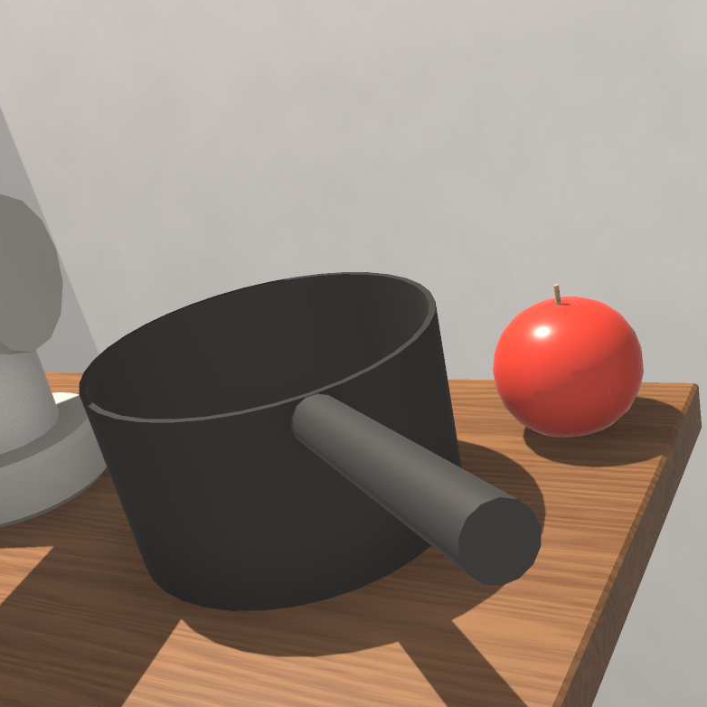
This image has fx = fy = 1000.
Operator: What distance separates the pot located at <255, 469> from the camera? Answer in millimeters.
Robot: 401 mm.
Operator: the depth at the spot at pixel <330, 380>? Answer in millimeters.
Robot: 562 mm.
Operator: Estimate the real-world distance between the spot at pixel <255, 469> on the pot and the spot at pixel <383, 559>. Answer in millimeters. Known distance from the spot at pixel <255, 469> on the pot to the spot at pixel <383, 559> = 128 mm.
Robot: 128 mm.
